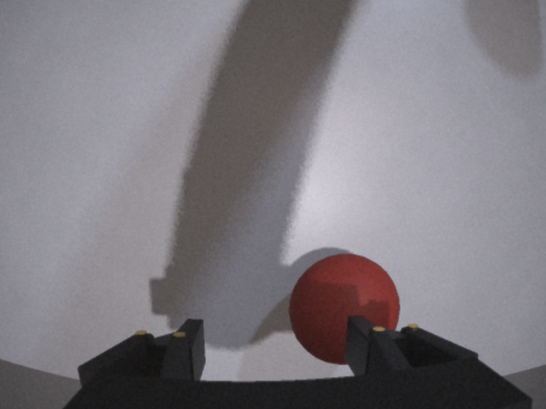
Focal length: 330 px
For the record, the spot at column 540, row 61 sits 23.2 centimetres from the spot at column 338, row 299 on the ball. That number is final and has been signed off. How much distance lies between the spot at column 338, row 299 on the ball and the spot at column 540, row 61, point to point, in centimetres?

23.2 centimetres

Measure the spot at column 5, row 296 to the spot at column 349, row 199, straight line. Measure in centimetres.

Approx. 23.2 centimetres

